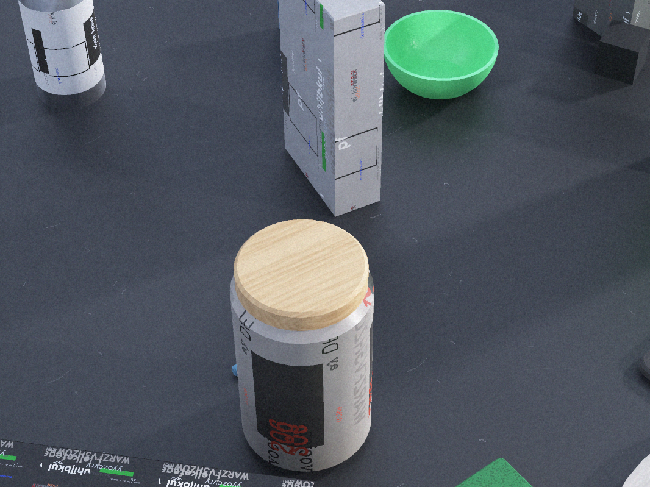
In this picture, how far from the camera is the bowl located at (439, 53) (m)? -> 1.09m.
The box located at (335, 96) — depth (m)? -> 0.887m.
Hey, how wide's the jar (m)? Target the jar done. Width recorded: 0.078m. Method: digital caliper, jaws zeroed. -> 0.078m.
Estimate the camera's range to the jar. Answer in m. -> 0.719m.
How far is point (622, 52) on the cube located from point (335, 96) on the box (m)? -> 0.289m.
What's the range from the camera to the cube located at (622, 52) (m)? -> 1.055m.
